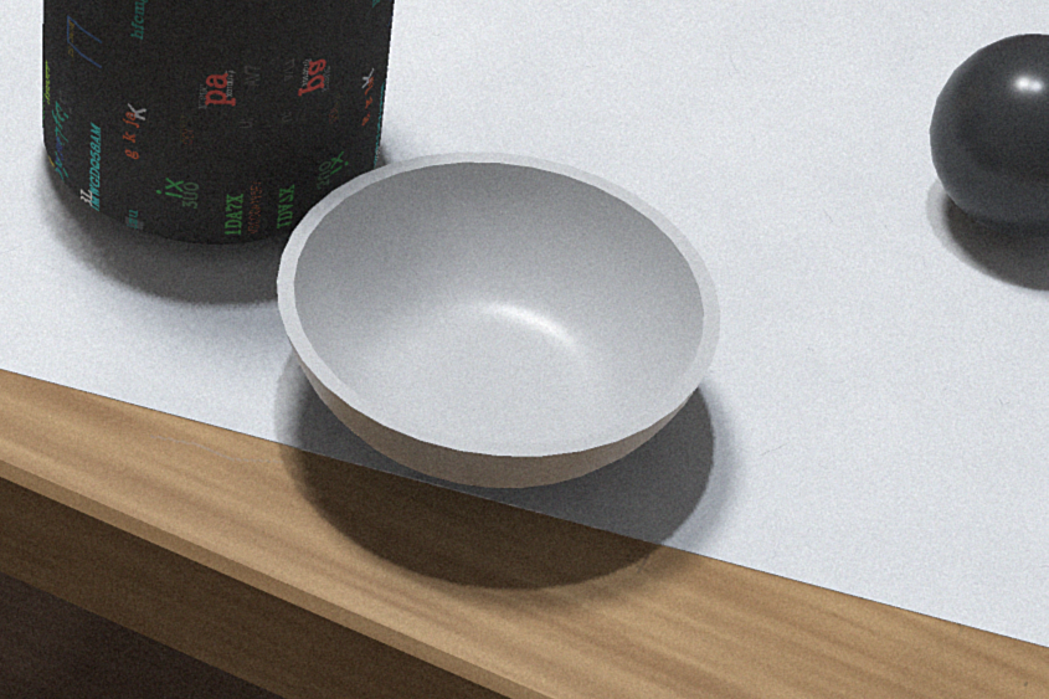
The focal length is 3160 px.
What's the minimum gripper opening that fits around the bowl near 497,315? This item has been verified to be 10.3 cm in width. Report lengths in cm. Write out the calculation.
Actual span ≈ 10.3 cm (given)
So the width is 10.3 cm.
